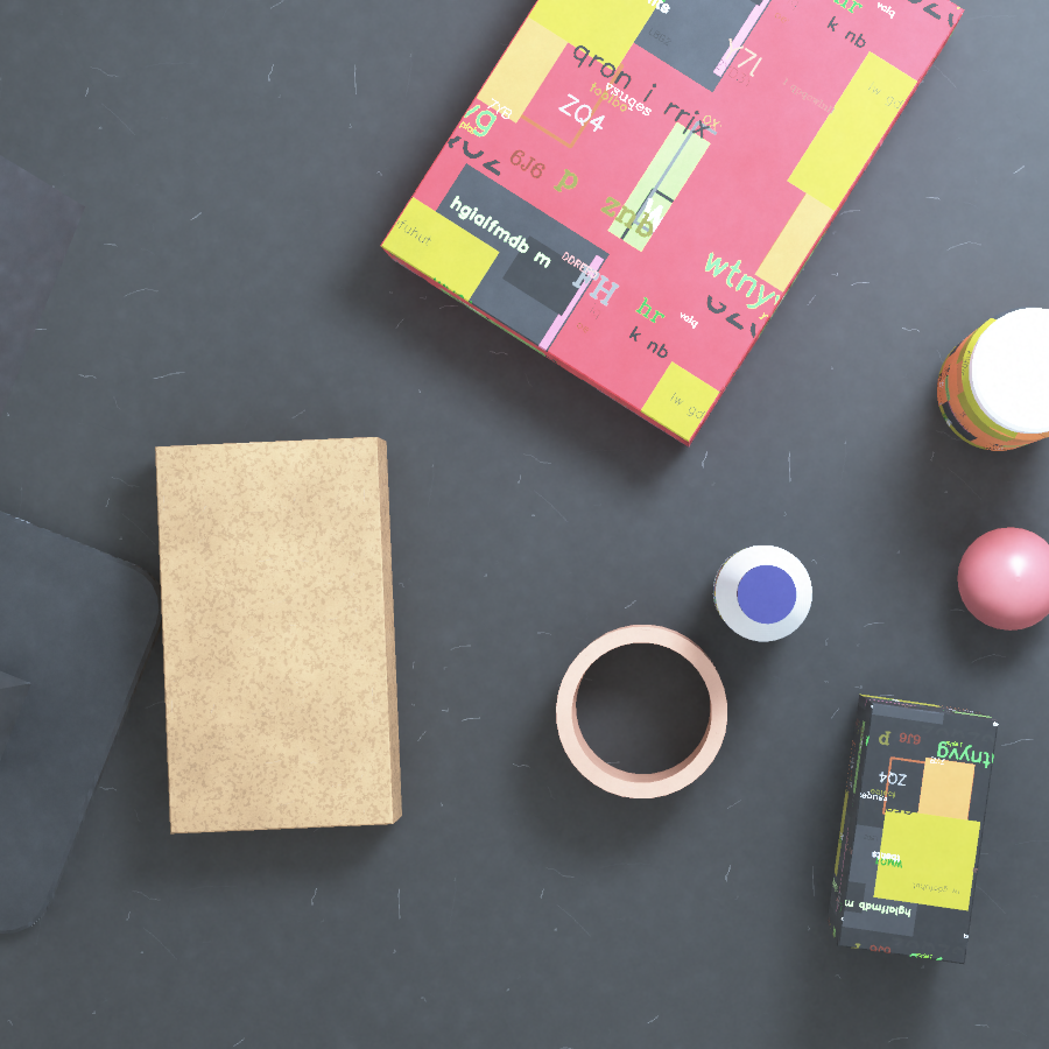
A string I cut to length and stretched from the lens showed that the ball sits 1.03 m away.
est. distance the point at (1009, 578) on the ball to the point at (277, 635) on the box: 0.36 m.
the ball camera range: 1.03 m.
